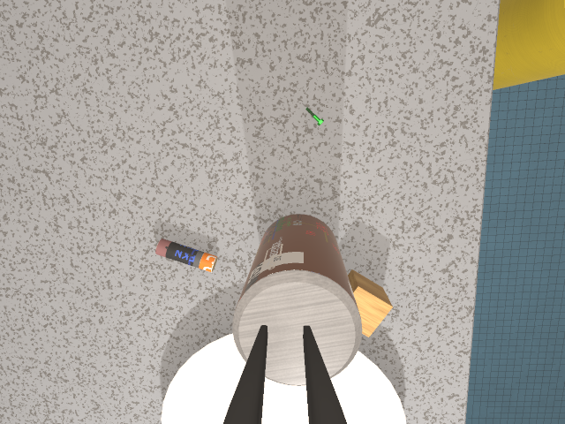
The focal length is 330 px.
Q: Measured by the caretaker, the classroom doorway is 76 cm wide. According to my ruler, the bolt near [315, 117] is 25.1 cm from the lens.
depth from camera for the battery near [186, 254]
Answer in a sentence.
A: The camera is separated from the battery near [186, 254] by 27.4 cm.
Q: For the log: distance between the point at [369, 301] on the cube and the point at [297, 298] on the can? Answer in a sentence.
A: The vector from the point at [369, 301] on the cube to the point at [297, 298] on the can has a length of 11.6 cm.
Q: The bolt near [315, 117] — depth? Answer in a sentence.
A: The camera sees the bolt near [315, 117] at a depth of 25.1 cm.
